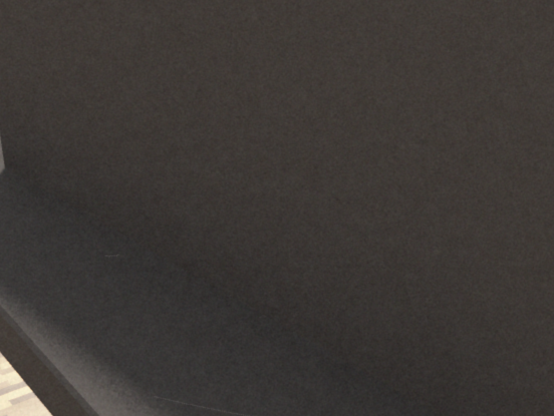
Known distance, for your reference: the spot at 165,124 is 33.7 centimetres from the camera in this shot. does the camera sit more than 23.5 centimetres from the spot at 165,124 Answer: Yes
